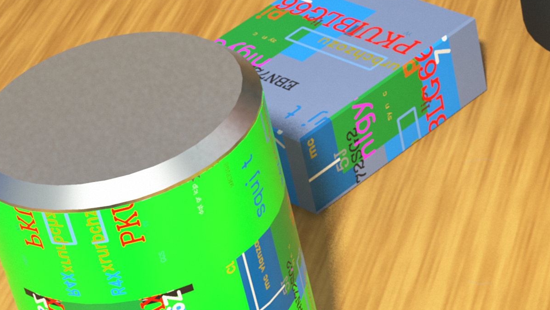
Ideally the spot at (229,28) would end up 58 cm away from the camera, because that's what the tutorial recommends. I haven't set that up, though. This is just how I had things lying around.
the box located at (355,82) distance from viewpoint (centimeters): 59.7
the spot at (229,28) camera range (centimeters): 70.2
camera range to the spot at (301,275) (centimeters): 47.9
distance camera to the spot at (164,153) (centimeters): 43.5
